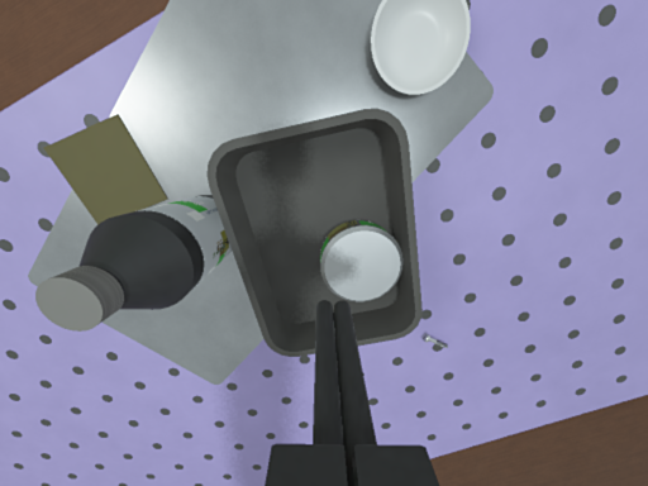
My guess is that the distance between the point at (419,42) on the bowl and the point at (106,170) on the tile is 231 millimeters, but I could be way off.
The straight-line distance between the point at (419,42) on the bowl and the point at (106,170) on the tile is 322 millimeters.
